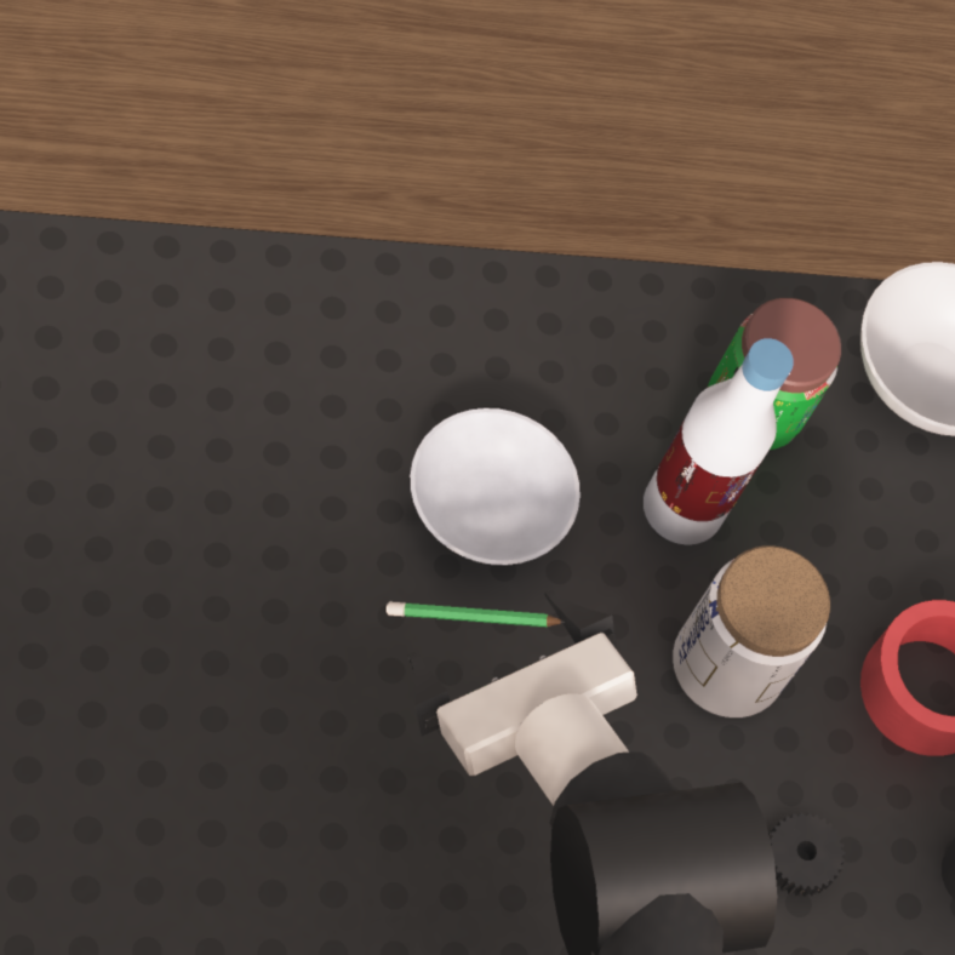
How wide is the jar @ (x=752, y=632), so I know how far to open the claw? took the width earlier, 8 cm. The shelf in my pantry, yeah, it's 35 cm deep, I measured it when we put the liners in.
8 cm
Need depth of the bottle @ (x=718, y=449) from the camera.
189 cm
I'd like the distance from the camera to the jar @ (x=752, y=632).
186 cm
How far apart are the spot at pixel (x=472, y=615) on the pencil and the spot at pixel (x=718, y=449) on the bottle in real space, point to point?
20 cm
